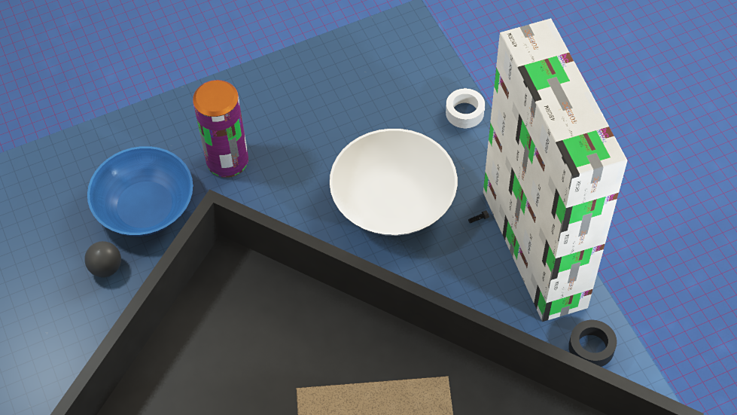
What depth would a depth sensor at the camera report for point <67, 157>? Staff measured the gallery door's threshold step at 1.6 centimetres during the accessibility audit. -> About 163 centimetres from the camera.
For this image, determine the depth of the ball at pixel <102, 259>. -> Maybe 150 centimetres.
